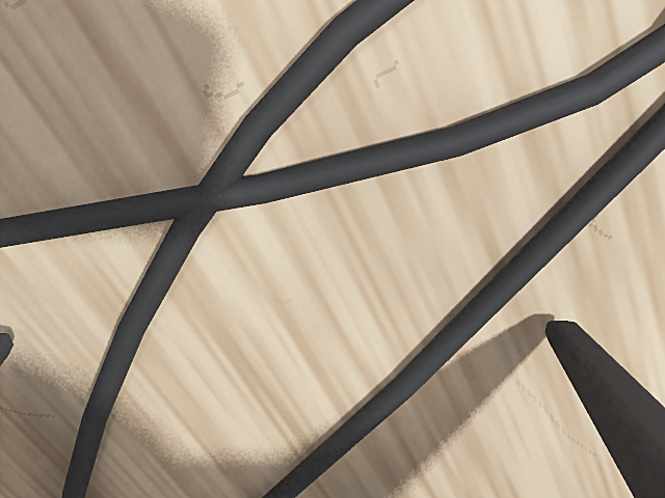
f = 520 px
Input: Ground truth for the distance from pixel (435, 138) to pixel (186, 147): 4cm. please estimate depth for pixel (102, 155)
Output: 8.6cm
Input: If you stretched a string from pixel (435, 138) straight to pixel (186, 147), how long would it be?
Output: 4cm
